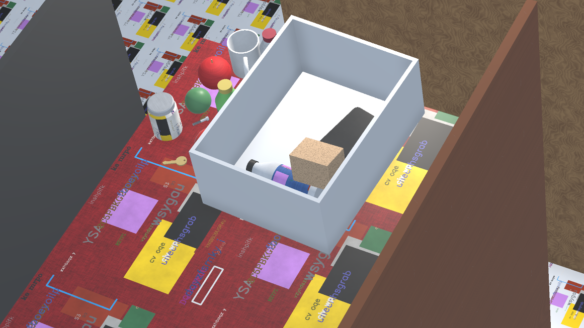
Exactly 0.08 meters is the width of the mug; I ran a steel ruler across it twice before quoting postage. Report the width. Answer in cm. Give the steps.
Real span ≈ 8.0 cm (as stated)
There's nothing to calculate: the width is 8.0 cm.
